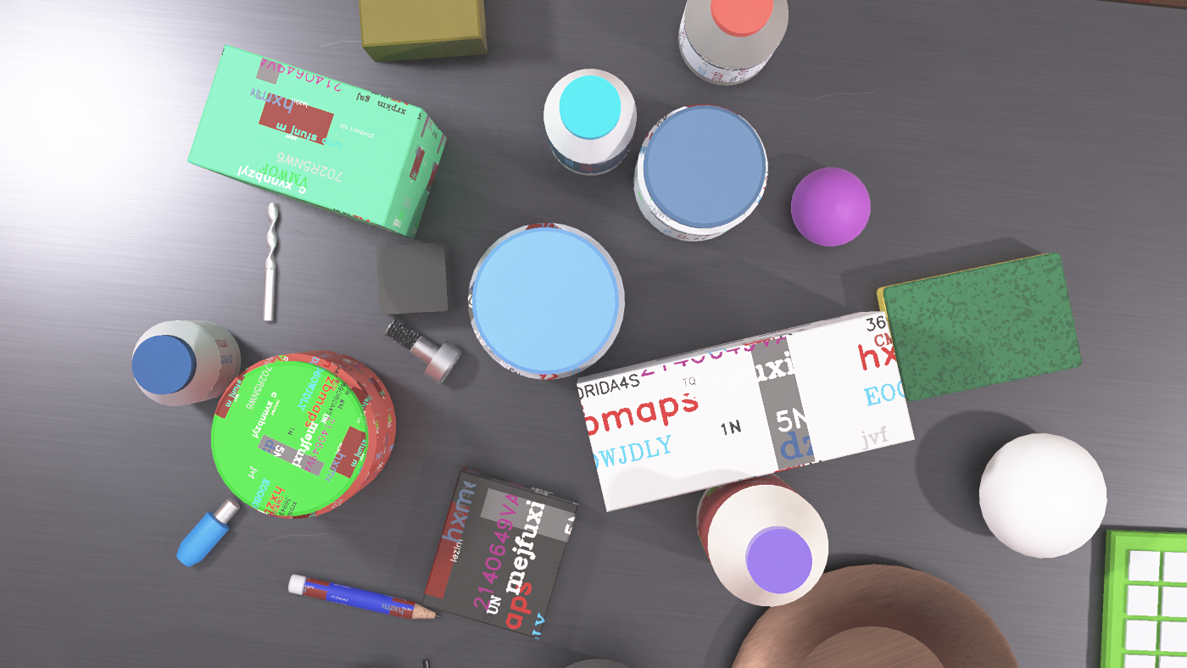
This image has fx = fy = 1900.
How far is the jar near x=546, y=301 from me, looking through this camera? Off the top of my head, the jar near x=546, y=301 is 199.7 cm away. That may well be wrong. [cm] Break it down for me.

True span ≈ 7.8 cm
Edges: (468, 301), (624, 301)
Apparent span = 624 − 468 = 156 px
Distance = focal length × true span / apparent span = 1900 × 7.8 / 156 = 95.0 cm
